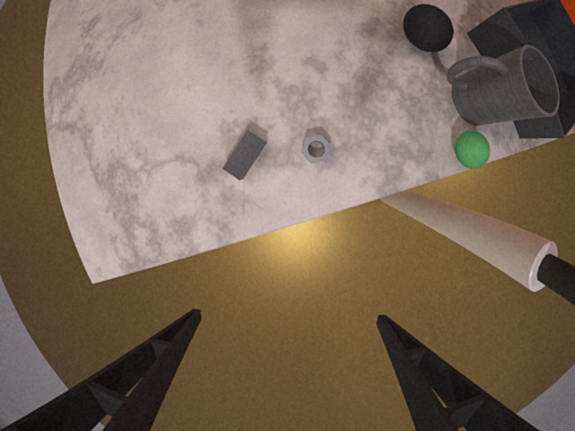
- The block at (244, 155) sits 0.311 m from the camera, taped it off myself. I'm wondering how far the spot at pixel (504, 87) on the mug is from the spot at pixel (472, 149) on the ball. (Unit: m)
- 0.103 m
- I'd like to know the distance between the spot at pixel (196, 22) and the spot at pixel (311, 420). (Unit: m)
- 3.181 m
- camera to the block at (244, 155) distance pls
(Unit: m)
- 0.311 m
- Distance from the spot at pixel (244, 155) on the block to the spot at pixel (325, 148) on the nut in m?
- 0.107 m
